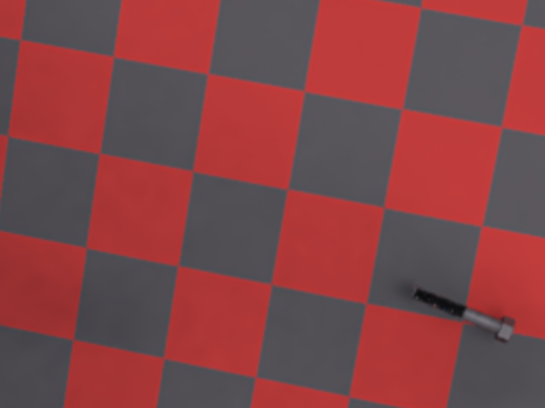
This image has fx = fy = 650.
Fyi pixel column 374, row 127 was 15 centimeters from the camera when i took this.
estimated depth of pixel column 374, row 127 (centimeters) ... 15
